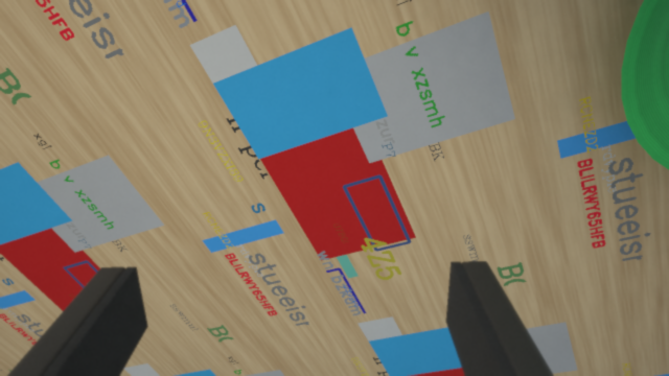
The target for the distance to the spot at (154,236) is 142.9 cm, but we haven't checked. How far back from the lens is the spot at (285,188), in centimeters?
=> approx. 30.4 cm
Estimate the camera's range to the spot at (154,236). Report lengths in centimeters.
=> approx. 34.3 cm
